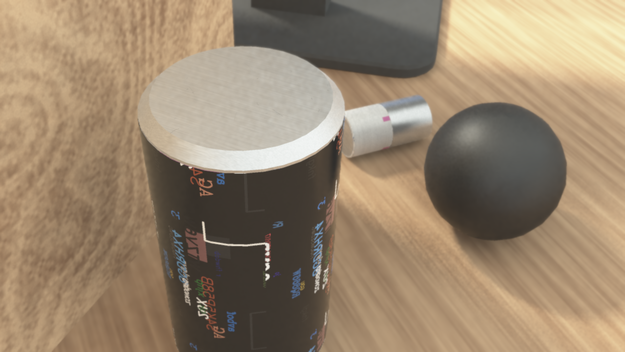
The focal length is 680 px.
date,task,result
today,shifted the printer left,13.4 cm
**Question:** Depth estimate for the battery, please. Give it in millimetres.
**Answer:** 373

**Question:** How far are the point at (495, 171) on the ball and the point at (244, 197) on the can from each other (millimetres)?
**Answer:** 139

